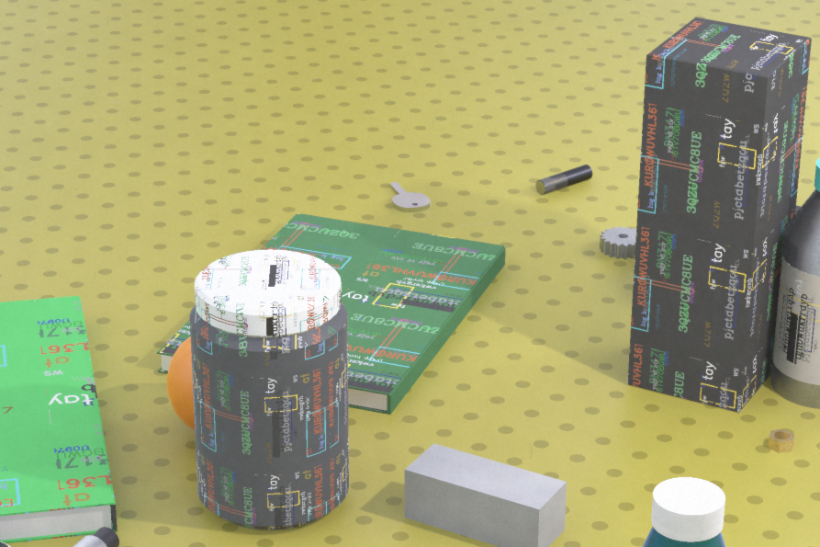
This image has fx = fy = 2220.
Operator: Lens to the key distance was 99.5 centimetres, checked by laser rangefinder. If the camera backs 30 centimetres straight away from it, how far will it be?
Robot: 129.5 centimetres
